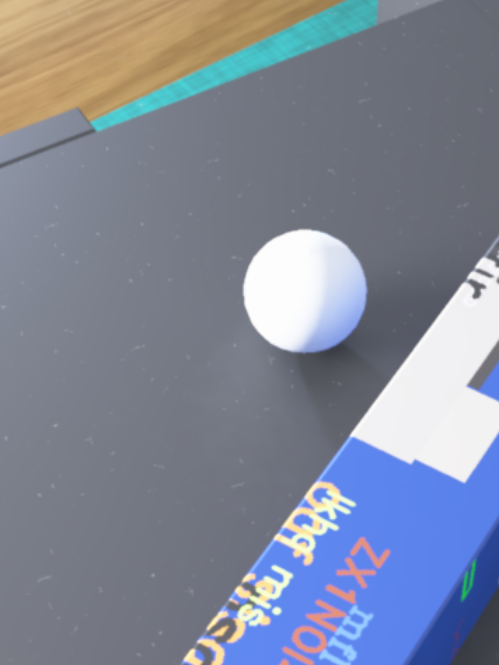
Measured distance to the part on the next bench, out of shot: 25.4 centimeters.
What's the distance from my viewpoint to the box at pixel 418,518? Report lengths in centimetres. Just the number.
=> 43.8
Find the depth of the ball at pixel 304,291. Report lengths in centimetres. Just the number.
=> 50
